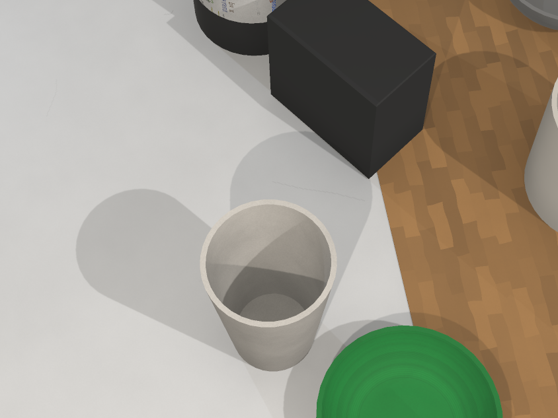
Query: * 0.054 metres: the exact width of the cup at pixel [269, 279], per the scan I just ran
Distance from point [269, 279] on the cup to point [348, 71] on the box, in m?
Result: 0.104
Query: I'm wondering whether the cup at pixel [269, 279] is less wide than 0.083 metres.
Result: yes
